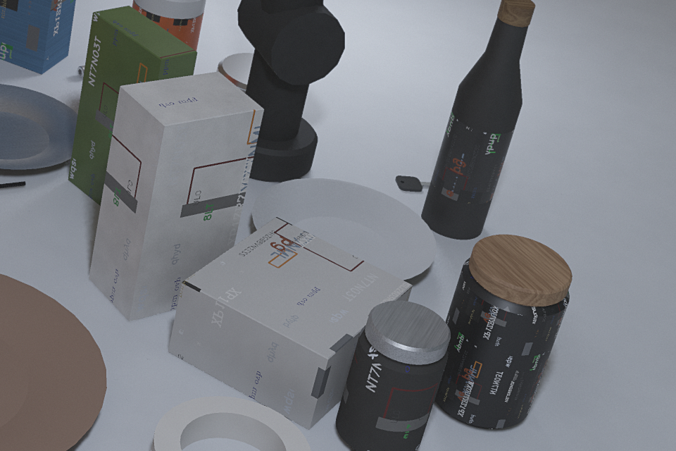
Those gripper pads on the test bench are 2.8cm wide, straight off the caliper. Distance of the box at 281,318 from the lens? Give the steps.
True span: about 13.4 cm
Edge pixels: (201, 269), (354, 353)
Span in the image = sqrt((354 - 201)^2 + (353 - 269)^2) = 175 px
Focal length: about 1530 px
Distance = focal length * true span / span in the image = 1530 * 13.4 / 175 = 117.2 cm
